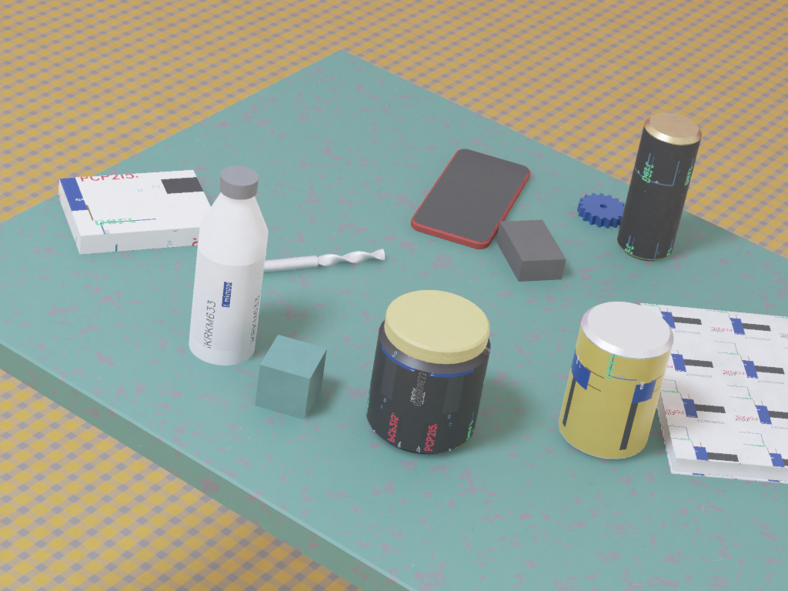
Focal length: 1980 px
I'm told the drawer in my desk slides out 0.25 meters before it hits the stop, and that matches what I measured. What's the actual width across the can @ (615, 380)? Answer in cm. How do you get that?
Distance from the camera ≈ 157.2 cm
Endpoints: (570, 369), (659, 391)
Span in pixels = √((659 − 570)² + (391 − 369)²) = 92 px
Real span = distance from the camera × span in pixels / focal length = 157.2 × 92 / 1980 = 7.3 cm
